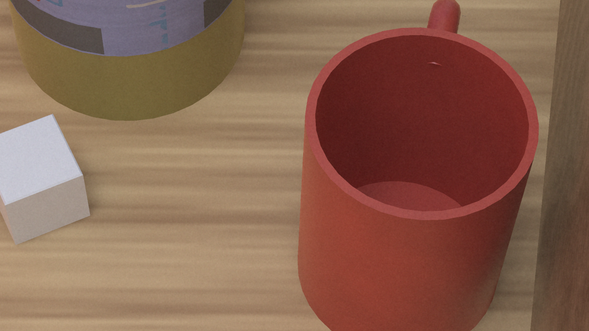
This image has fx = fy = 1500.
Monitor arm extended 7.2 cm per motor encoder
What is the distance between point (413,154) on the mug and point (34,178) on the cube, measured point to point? I'd say 13.1 cm.
